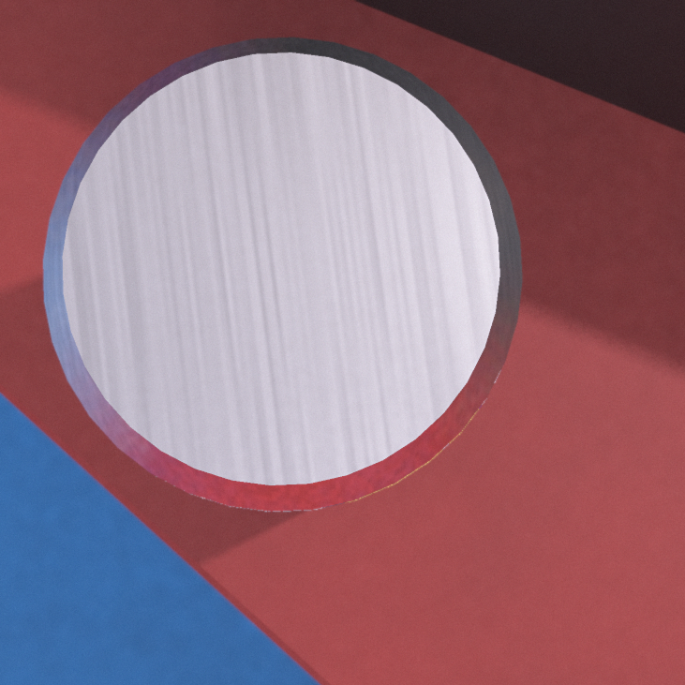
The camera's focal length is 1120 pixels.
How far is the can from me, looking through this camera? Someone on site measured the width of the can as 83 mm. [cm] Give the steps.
True size = 8.3 cm (from the question)
Edges: (71, 165), (493, 383)
Size in pixels = √((493 - 71)² + (383 - 165)²) = 475 px
Distance = focal length × true size / size in pixels = 1120 × 8.3 / 475 = 19.6 cm
